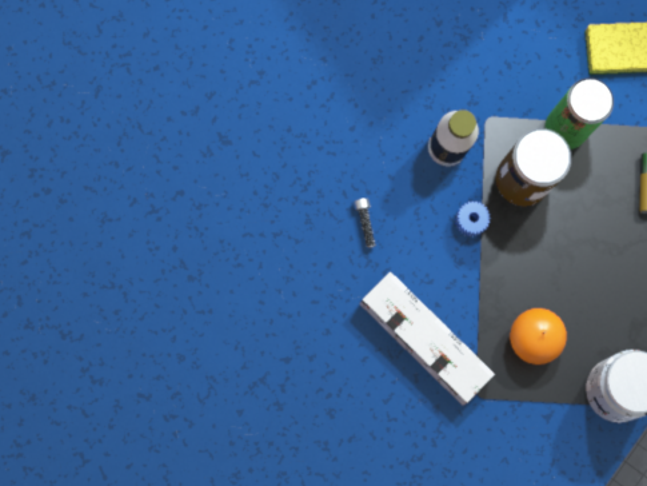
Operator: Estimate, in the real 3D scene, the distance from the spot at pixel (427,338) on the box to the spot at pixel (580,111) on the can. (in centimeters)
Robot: Approx. 31 centimetres.
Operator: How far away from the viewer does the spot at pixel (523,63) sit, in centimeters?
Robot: Approx. 213 centimetres.
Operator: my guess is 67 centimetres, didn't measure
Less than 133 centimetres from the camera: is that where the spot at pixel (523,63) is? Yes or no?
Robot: No.
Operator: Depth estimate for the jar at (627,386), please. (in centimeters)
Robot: Approx. 197 centimetres.
